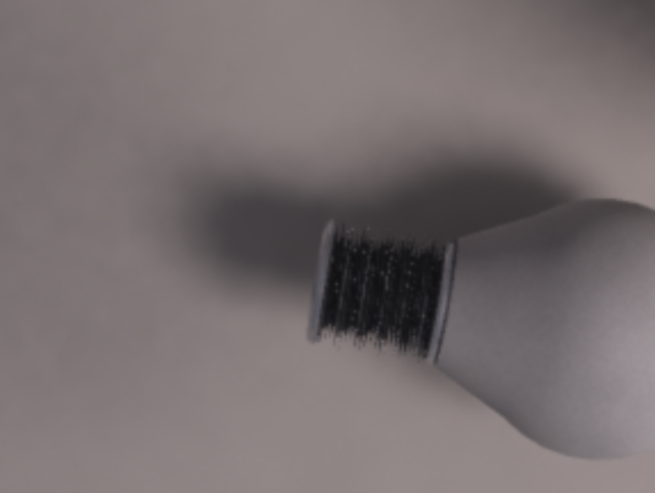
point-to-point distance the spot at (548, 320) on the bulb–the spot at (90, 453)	11.3 cm
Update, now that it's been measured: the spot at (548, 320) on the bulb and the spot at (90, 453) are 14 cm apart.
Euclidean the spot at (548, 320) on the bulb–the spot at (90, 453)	14 cm
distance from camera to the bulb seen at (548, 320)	26.1 cm
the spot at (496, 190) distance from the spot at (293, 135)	5.7 cm
